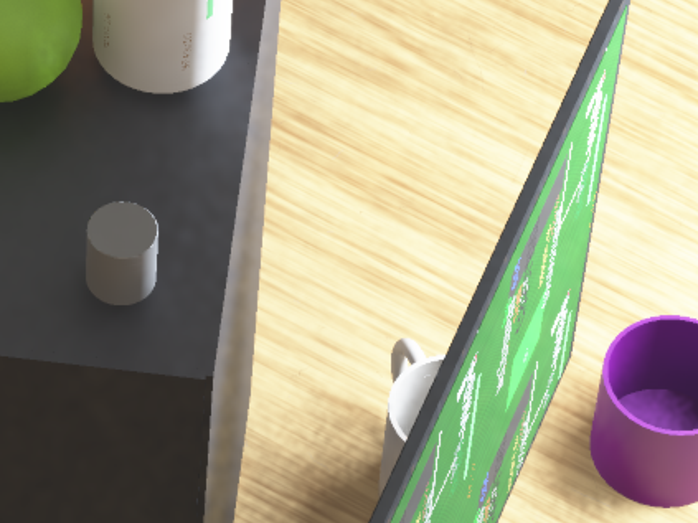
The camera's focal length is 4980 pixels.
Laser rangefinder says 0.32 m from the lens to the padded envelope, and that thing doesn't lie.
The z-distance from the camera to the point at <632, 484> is 2.92 m.
